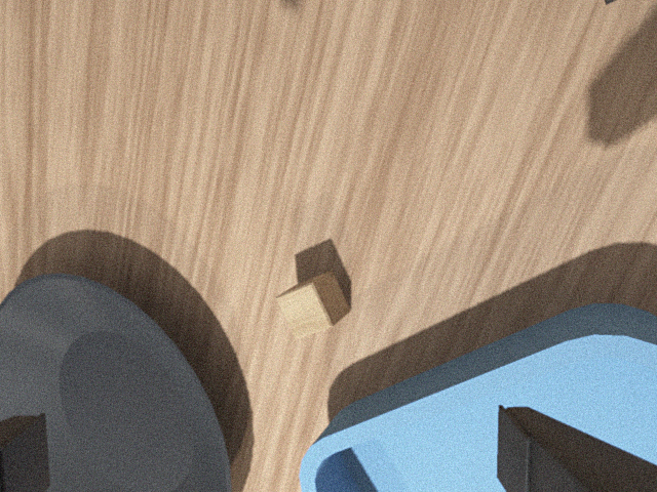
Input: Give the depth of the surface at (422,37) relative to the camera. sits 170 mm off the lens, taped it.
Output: The camera is 170 mm from the surface at (422,37).
